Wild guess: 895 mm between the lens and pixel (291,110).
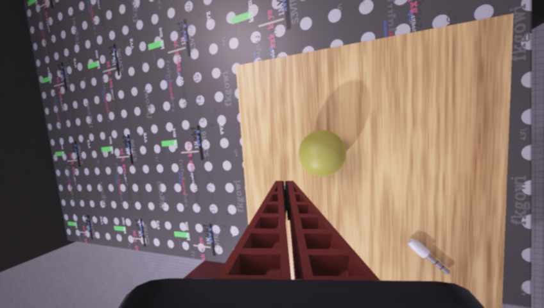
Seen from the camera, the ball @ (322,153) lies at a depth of 261 mm.
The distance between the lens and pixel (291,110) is 326 mm.
